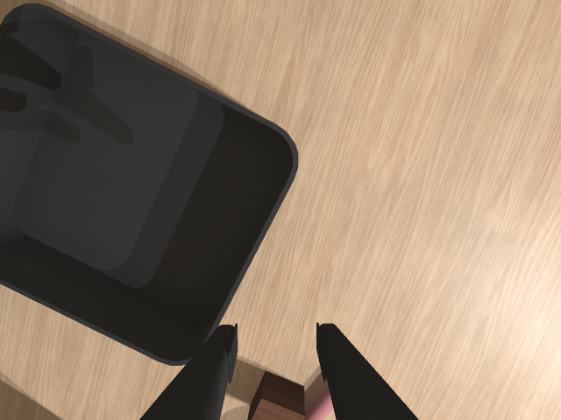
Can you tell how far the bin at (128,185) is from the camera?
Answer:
about 31 cm
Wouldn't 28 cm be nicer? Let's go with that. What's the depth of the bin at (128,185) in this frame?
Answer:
about 31 cm
